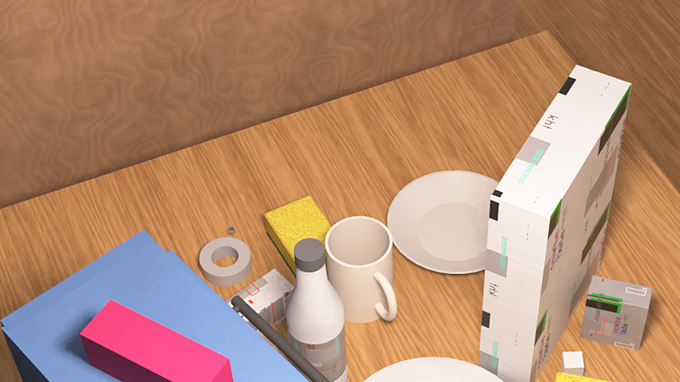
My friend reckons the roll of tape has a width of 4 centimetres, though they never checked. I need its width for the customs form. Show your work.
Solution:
Distance from the camera ≈ 158.1 cm
Endpoints: (199, 261), (250, 261)
Size in pixels = 250 - 199 = 51 px
Focal length ≈ 1350 px
Actual size = distance from the camera × size in pixels / focal length = 158.1 × 51 / 1350 = 6.0 cm
